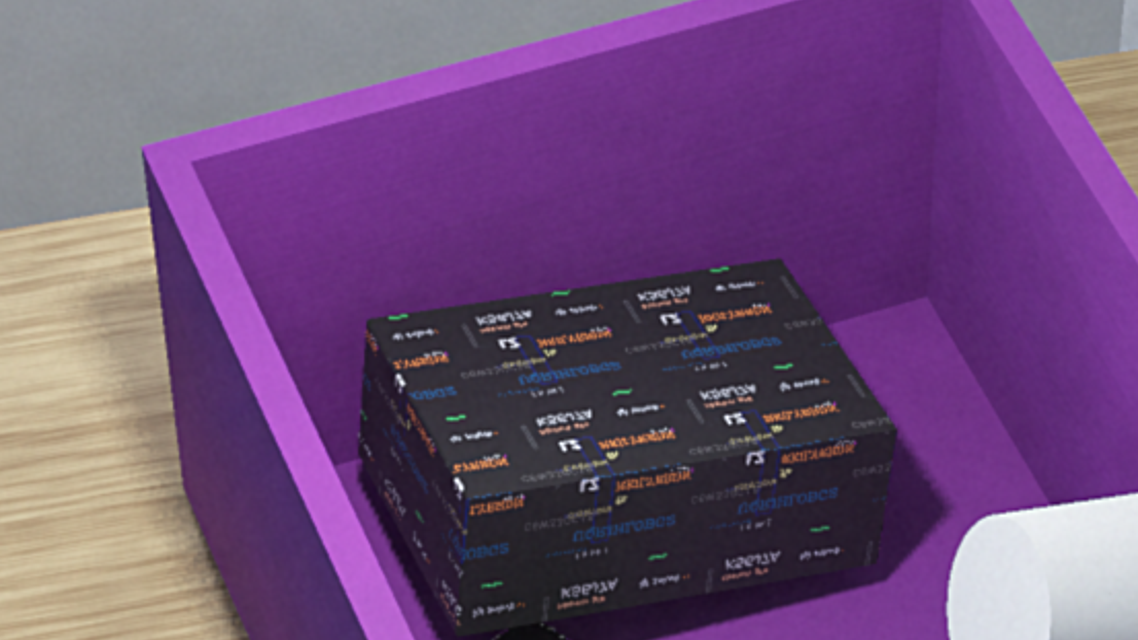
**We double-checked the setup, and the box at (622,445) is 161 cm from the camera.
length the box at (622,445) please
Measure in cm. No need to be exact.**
18 cm

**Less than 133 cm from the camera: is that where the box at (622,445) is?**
no

